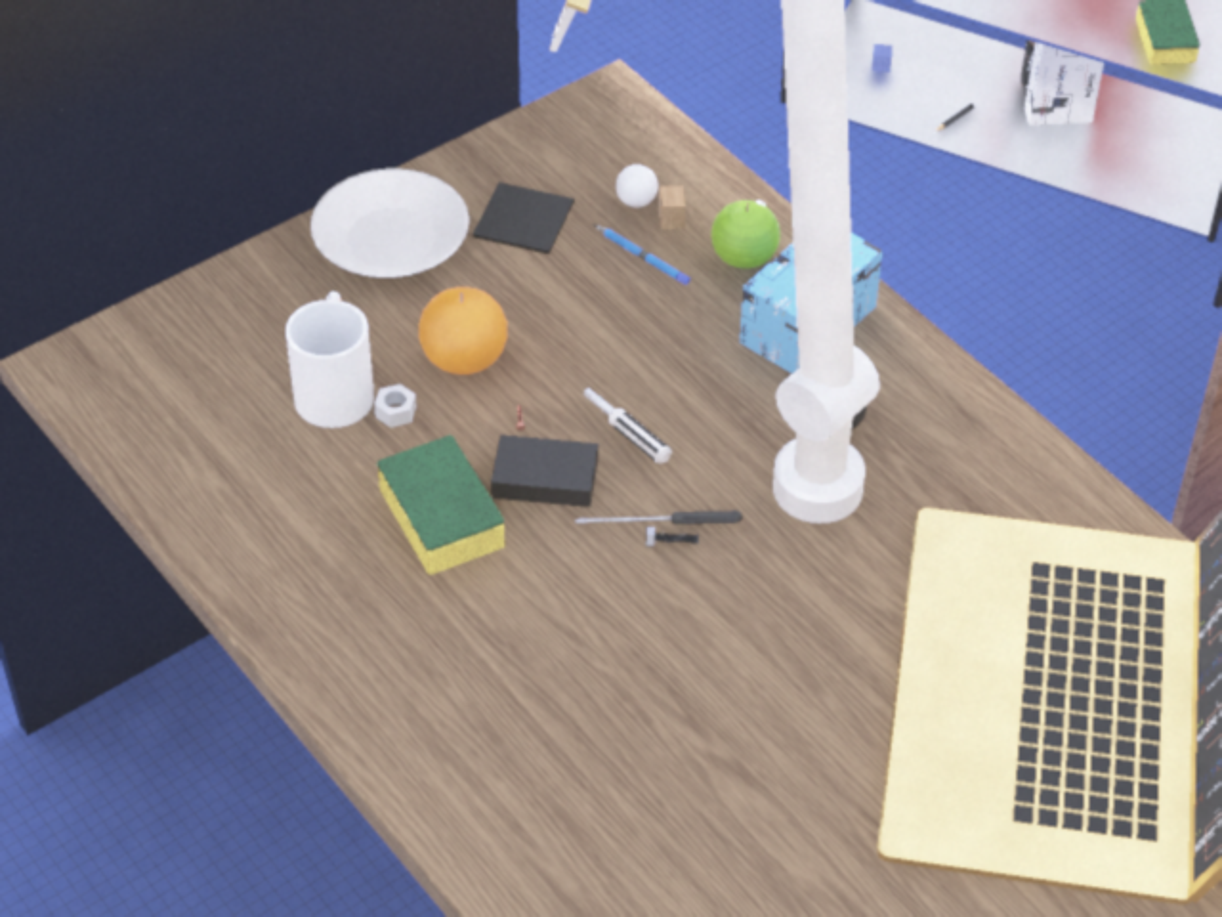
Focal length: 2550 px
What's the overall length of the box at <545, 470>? 0.09 m
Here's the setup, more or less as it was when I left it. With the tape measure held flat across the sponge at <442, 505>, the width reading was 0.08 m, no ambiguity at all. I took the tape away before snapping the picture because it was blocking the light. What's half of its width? 0.04 m
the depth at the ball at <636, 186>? 2.48 m
